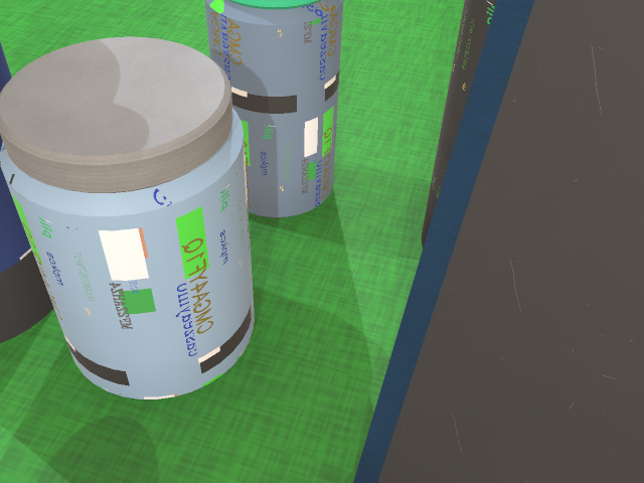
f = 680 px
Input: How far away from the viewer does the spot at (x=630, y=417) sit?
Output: Around 0.188 m.
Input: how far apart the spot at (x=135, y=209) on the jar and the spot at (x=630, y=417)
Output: Approximately 0.159 m.
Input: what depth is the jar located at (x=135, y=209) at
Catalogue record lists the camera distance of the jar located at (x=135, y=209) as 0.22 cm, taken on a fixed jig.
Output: That 0.22 cm doesn't fit this picture. I'd estimate 0.217 m.
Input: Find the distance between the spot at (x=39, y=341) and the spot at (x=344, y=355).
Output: They're about 0.142 m apart.
